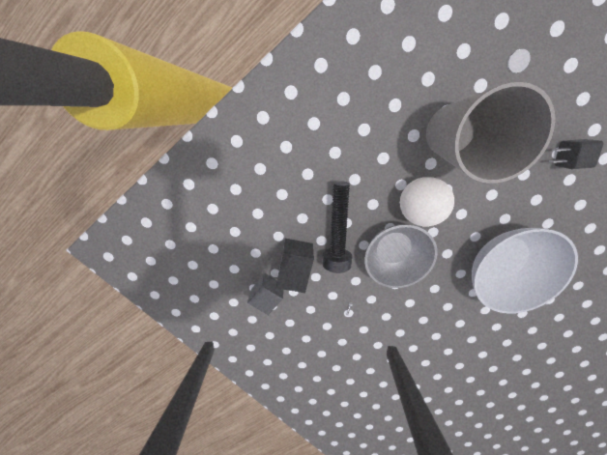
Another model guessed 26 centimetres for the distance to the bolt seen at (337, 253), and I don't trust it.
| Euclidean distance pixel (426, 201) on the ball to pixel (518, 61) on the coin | 17 centimetres |
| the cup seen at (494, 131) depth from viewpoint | 28 centimetres |
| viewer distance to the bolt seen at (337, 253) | 34 centimetres |
